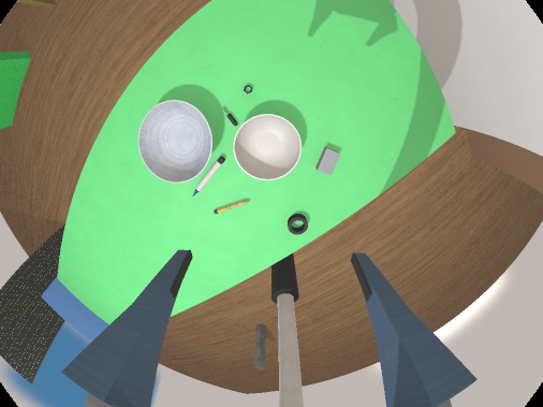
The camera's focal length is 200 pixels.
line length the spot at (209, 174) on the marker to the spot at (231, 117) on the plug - 13.1 cm.
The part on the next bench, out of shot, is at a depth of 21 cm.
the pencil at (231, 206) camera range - 46.4 cm.
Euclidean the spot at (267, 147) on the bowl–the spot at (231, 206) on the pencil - 16 cm.
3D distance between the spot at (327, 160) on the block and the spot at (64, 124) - 182.6 cm.
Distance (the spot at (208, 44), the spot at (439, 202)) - 169.3 cm.
